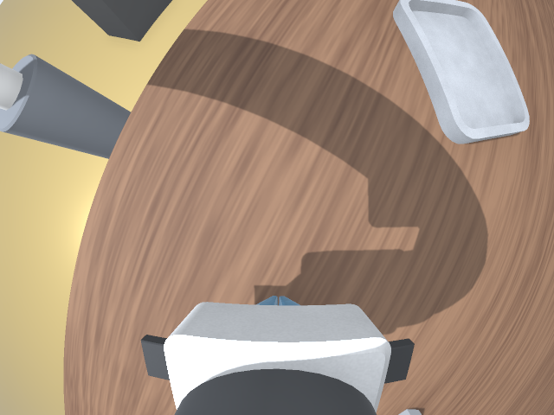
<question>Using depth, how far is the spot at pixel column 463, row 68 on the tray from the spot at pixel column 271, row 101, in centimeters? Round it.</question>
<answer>16 cm</answer>
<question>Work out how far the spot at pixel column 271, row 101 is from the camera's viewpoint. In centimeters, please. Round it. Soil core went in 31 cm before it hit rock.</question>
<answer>15 cm</answer>
